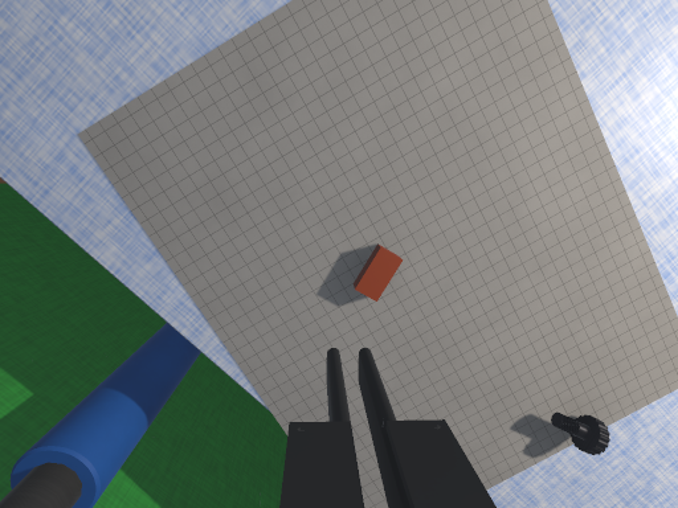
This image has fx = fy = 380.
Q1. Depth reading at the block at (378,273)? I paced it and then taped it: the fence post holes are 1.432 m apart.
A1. 0.364 m

